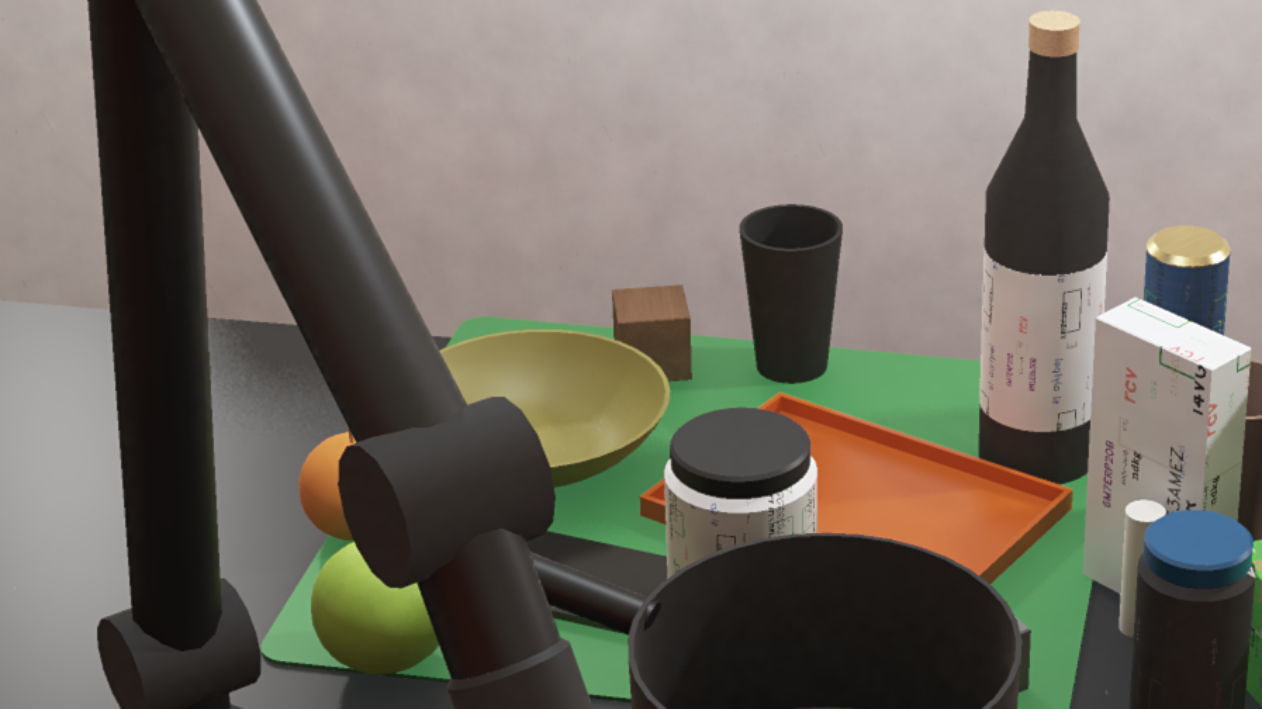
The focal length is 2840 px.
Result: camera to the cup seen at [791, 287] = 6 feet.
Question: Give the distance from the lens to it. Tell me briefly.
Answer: Along the camera's viewing axis, the cup seen at [791, 287] is 6 feet out.

